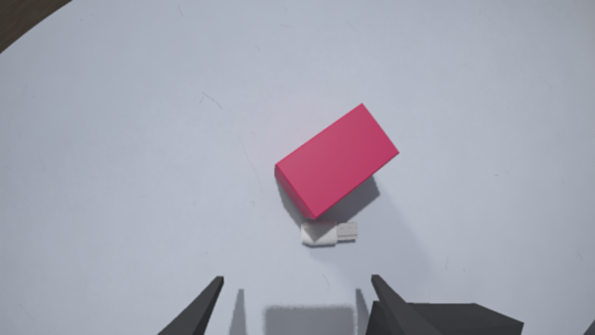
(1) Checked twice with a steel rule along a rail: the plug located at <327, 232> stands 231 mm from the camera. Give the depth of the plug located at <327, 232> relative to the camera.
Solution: Based on your figure, 231 mm.
